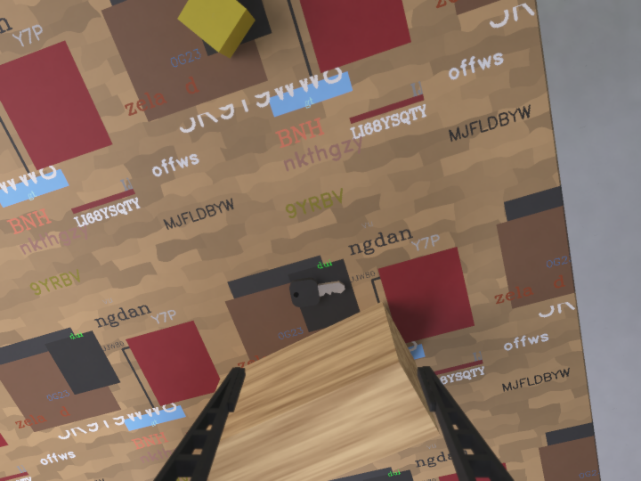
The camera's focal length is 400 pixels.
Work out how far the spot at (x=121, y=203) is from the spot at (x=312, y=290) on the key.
14 cm
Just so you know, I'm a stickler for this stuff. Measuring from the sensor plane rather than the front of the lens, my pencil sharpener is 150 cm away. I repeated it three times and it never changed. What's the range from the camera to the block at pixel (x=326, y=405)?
22 cm
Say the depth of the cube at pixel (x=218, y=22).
21 cm
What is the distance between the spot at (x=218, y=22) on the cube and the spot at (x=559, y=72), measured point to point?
86 cm
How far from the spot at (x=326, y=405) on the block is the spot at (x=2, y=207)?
25 cm
